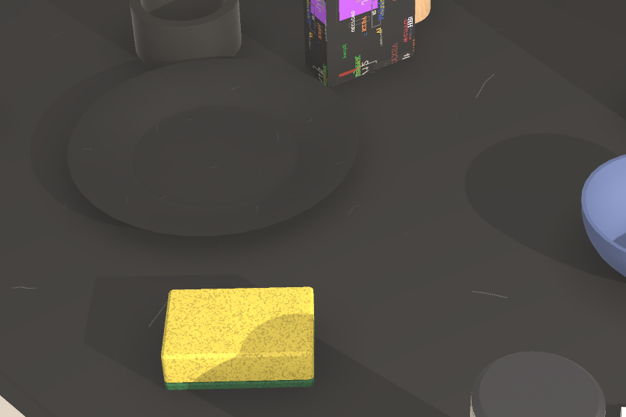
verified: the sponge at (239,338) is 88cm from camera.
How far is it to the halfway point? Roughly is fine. 44cm
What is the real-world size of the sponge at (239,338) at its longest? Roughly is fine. 10cm
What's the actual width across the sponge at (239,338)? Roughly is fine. 7cm
